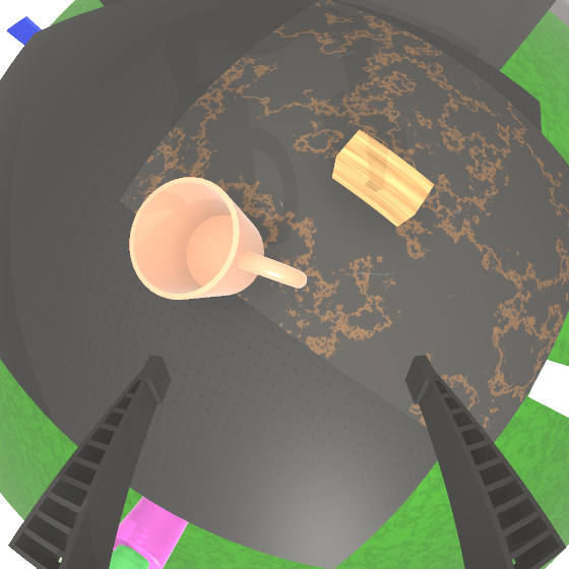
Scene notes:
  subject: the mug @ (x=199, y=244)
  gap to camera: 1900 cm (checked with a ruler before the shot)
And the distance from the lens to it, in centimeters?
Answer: It looks closer to 20.6 cm, so I'd double-check that 1900 cm.
